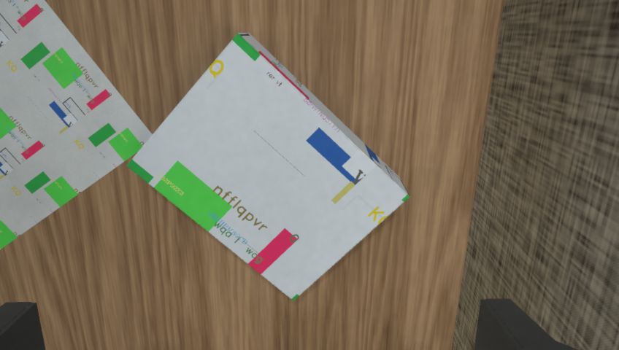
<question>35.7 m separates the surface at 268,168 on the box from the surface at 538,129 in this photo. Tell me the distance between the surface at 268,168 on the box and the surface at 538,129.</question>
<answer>About 35.7cm, going by the photo. Is 35.7 m a typo?</answer>
